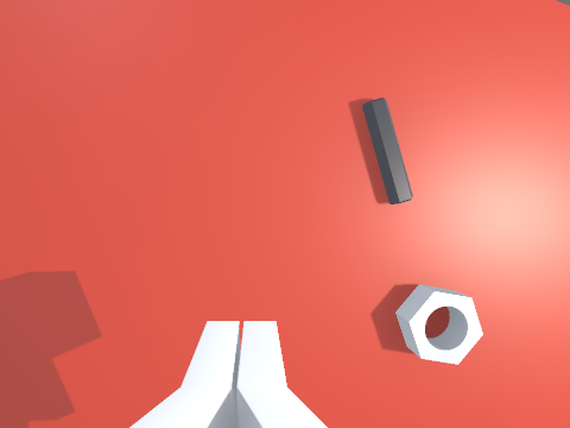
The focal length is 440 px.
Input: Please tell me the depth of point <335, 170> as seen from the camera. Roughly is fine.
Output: Depth: 7 inches.
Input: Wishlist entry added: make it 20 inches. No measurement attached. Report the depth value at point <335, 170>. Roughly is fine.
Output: Close to 7 inches.
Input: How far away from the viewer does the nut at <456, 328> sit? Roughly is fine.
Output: The camera is 7 inches from the nut at <456, 328>.
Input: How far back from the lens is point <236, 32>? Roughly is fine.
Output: About 6 inches.
